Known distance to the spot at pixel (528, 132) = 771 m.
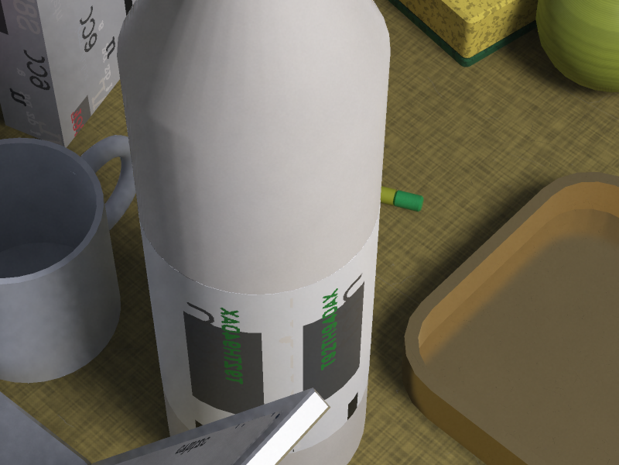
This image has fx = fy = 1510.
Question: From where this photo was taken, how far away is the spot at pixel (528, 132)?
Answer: That 771 m doesn't fit this picture. I'd estimate 771 mm.

